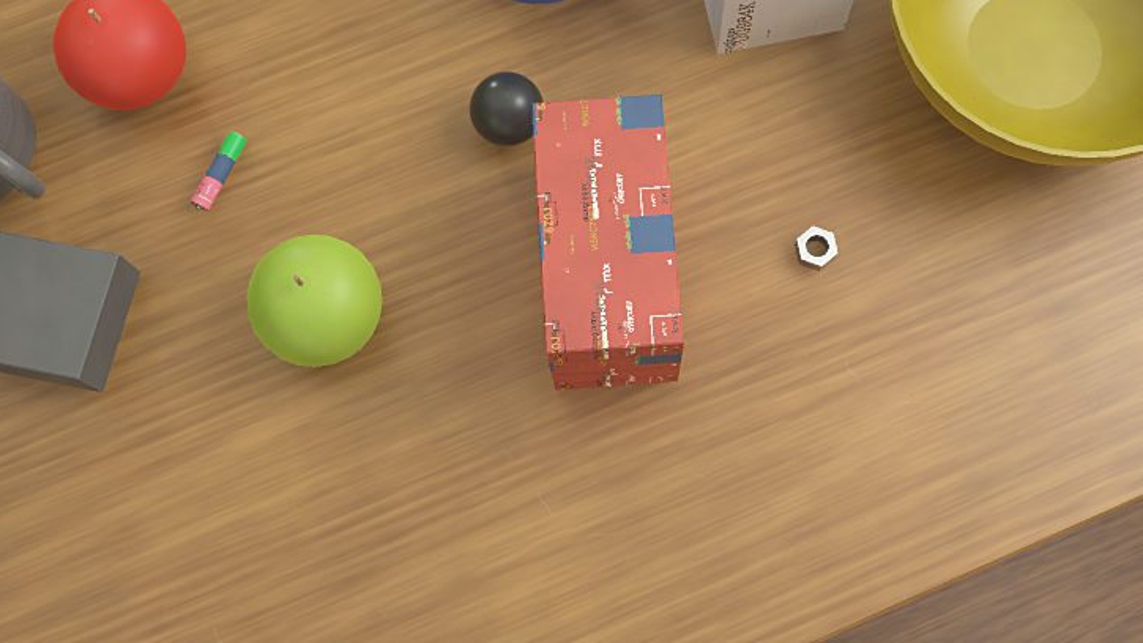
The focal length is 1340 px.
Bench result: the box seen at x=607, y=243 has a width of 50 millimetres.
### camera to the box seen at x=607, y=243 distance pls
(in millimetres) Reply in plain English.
It's 499 millimetres away.

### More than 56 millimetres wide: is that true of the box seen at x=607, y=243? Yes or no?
no

